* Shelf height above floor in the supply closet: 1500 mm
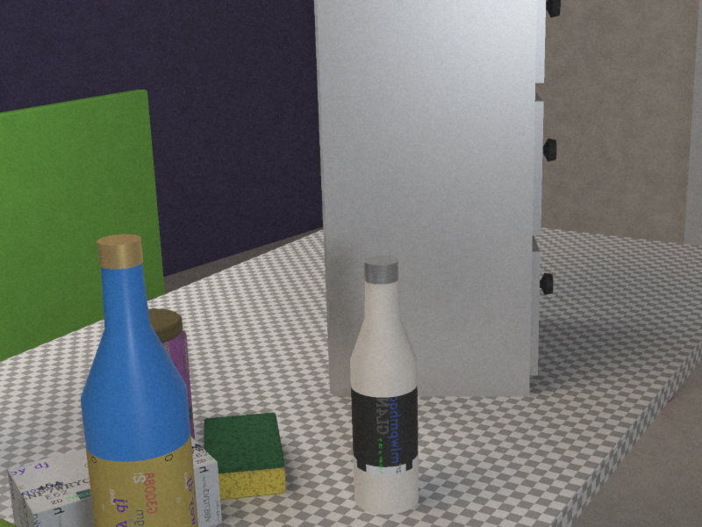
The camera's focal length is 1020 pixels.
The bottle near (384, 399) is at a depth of 897 mm.
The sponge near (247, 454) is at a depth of 978 mm.
